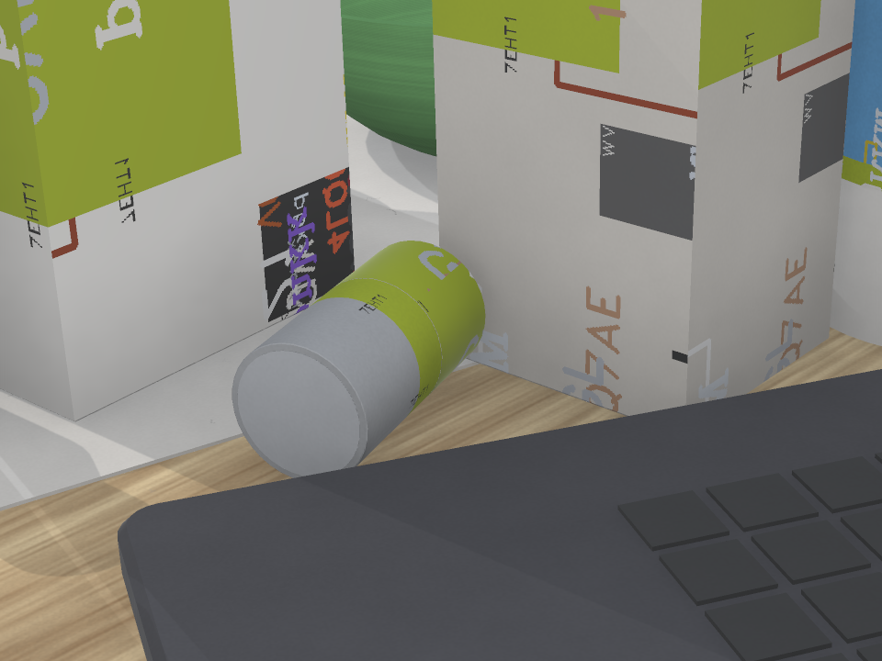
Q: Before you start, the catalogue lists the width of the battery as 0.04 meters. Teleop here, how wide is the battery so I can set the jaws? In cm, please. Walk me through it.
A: True size ≈ 4.0 cm (given)
Answer: 4.0 cm
